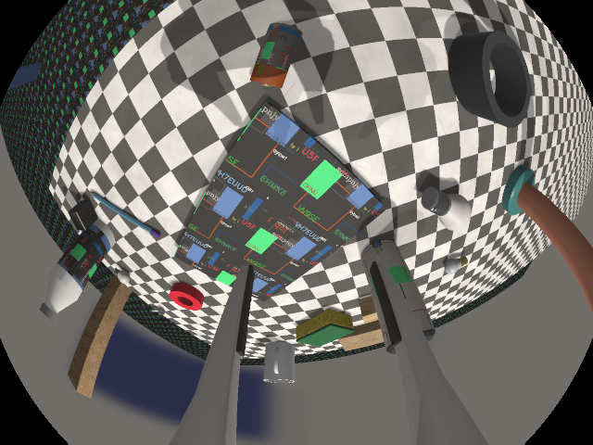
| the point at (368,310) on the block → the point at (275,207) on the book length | 24.3 cm |
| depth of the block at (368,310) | 29.9 cm |
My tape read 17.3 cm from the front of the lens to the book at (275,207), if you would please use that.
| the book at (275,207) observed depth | 17.3 cm |
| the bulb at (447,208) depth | 15.5 cm |
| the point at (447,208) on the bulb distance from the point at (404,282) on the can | 8.5 cm |
